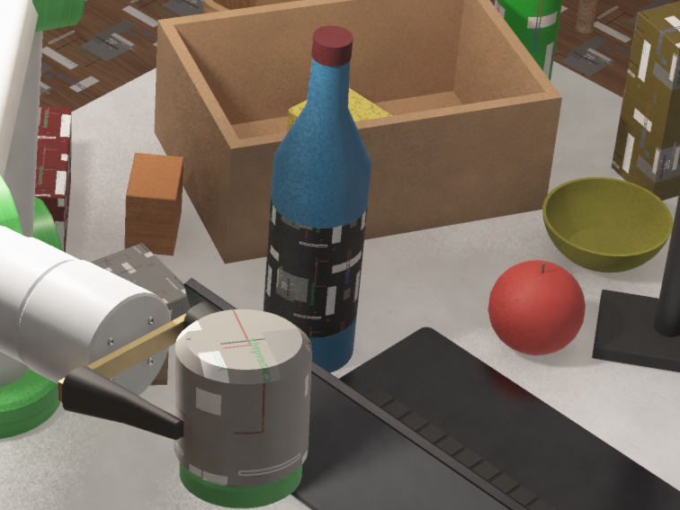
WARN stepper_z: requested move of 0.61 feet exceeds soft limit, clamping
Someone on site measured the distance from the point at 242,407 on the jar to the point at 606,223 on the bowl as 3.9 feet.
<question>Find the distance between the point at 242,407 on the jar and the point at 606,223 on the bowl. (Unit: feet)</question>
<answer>3.9 feet</answer>
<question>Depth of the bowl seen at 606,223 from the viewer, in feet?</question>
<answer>10.2 feet</answer>
